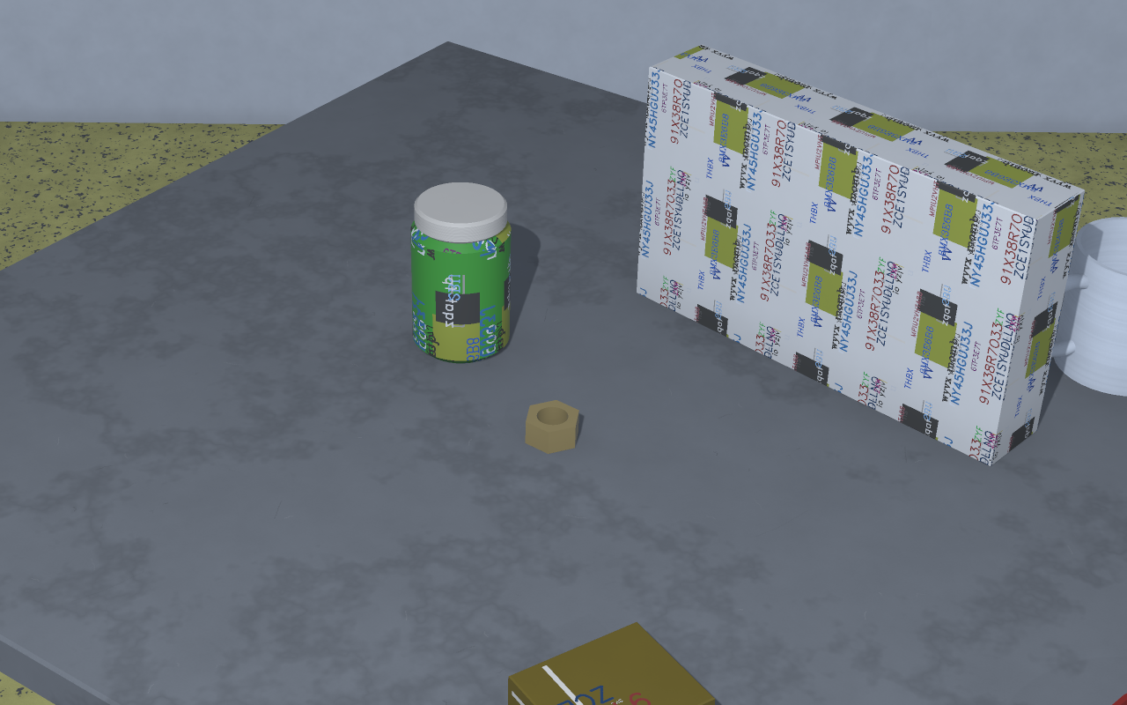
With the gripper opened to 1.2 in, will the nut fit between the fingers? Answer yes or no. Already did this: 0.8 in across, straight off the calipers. Yes.
